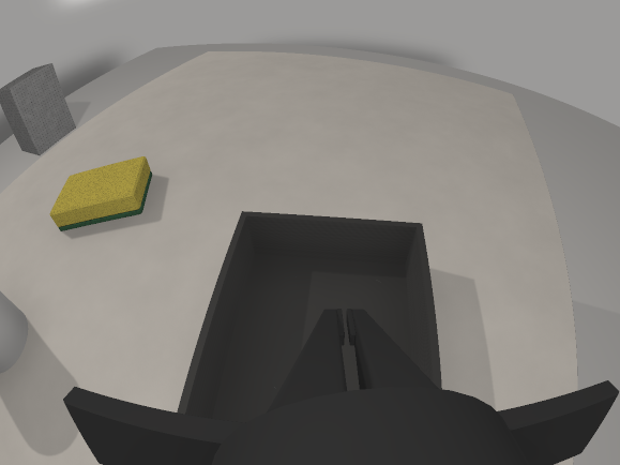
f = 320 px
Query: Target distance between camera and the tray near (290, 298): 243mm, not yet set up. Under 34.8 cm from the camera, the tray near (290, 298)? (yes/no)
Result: Yes.
